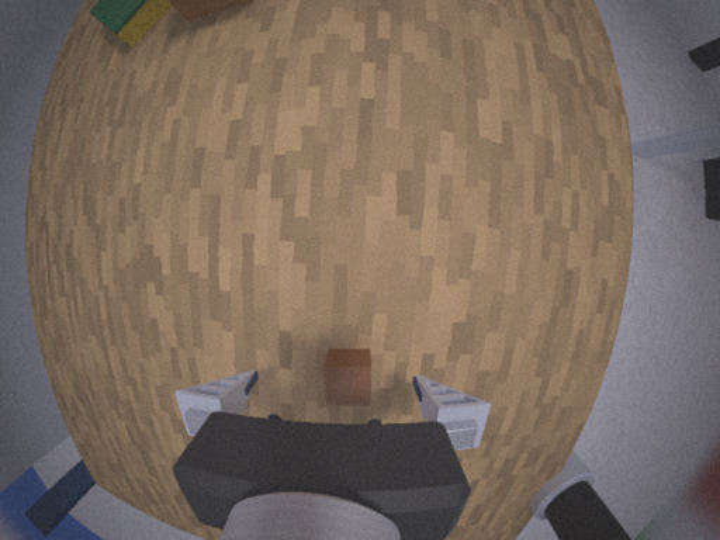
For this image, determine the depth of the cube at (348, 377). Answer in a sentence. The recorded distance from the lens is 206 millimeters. The depth is 206 millimeters.
